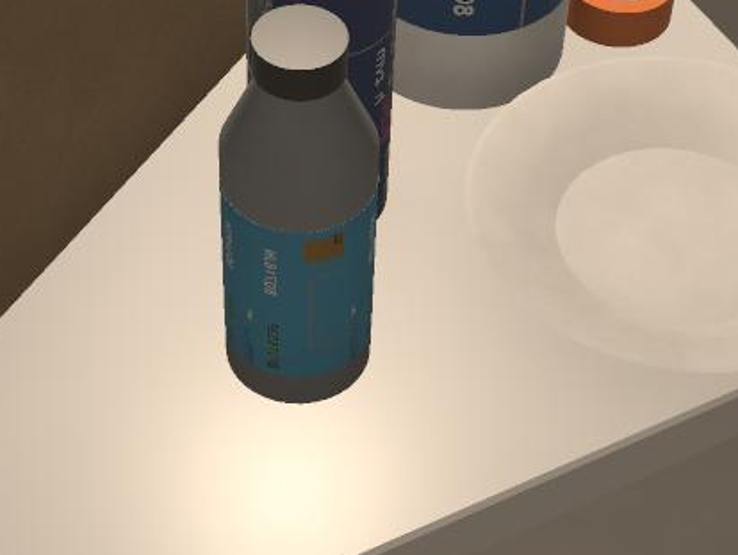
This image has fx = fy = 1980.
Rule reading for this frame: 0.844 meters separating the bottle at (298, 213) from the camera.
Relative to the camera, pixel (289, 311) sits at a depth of 0.892 meters.
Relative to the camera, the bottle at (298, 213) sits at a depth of 0.844 meters.
